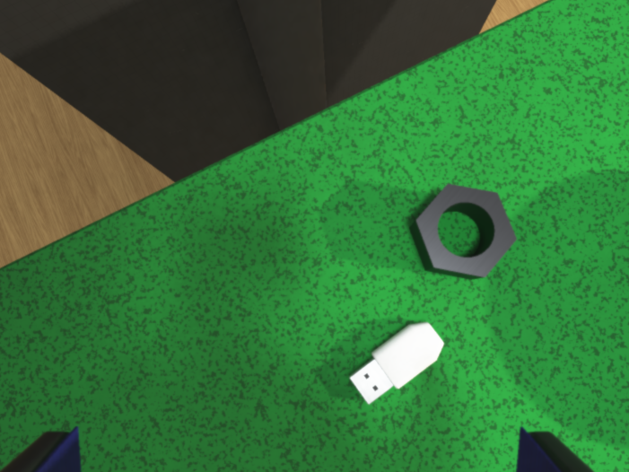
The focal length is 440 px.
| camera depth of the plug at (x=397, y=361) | 163 mm. |
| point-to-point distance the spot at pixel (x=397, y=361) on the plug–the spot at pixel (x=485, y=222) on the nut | 63 mm. |
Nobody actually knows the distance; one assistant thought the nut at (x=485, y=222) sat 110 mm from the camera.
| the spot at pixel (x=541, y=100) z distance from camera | 184 mm. |
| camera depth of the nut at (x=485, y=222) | 167 mm. |
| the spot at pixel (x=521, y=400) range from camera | 167 mm. |
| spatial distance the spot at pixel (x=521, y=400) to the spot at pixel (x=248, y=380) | 106 mm. |
